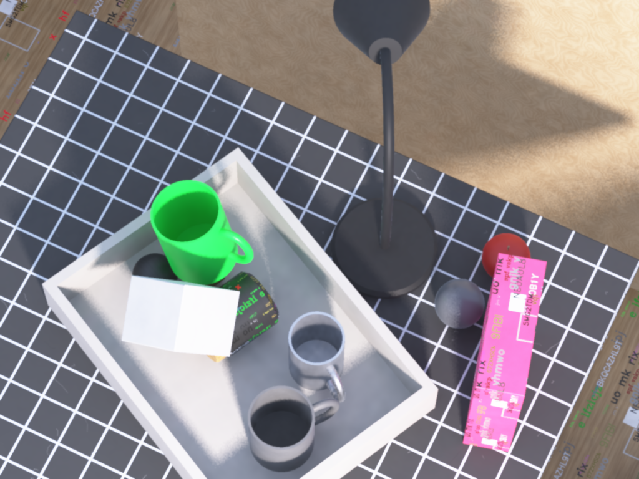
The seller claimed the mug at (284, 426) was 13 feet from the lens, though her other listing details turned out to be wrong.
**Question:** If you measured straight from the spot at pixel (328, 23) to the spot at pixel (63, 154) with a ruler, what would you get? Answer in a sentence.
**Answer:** The Euclidean distance from the spot at pixel (328, 23) to the spot at pixel (63, 154) measures 1.8 feet.

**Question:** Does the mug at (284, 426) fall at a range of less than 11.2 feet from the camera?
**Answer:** yes

